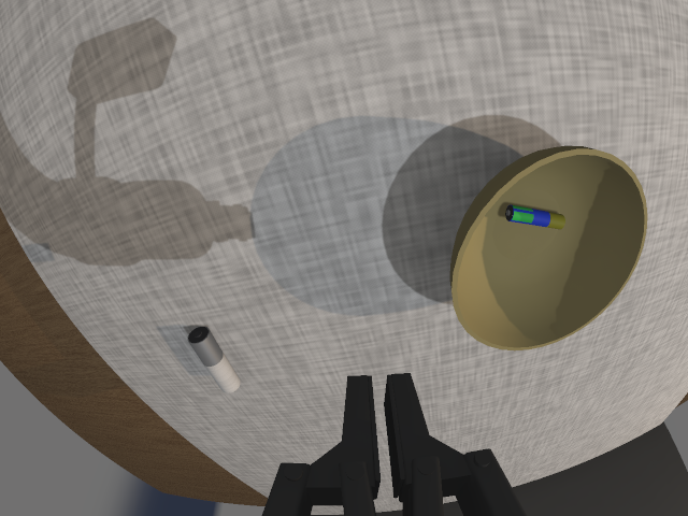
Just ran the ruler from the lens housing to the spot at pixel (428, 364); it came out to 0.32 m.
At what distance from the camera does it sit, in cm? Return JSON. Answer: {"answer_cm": 32}
